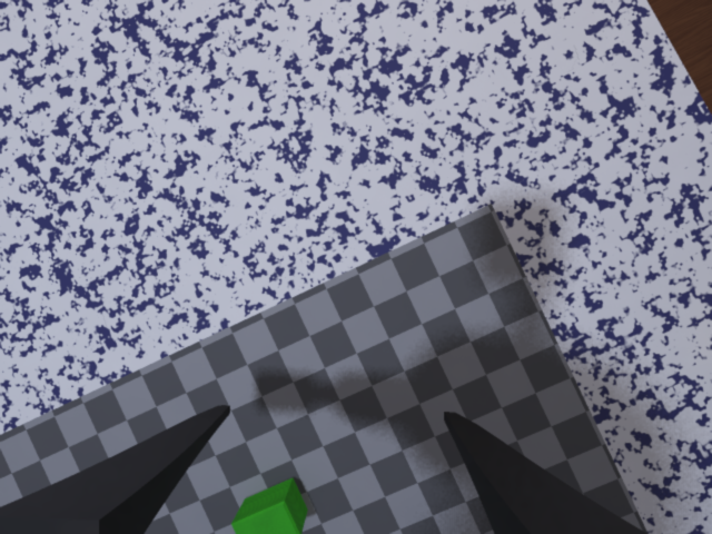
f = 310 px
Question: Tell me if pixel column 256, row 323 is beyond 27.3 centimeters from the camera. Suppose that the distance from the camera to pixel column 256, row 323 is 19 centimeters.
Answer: no

